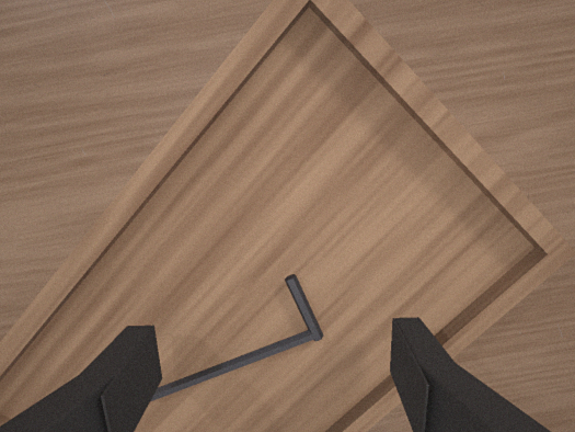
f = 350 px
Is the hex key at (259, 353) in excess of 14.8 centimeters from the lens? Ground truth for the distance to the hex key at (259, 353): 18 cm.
yes
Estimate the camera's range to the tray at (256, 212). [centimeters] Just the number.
16.6
